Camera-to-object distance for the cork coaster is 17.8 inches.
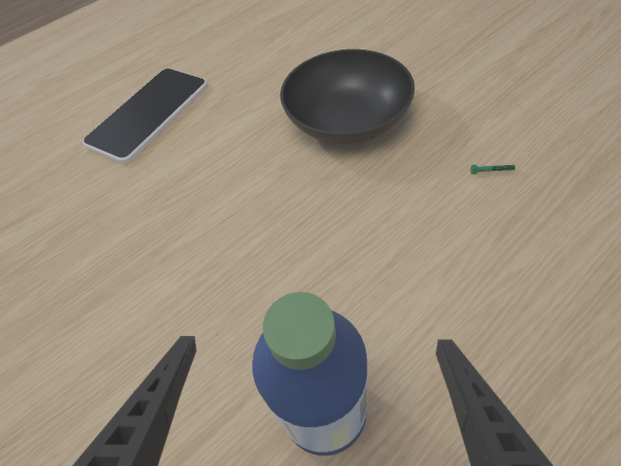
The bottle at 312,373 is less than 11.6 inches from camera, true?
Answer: Yes
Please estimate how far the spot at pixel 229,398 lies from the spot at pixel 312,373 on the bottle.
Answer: 5.7 inches
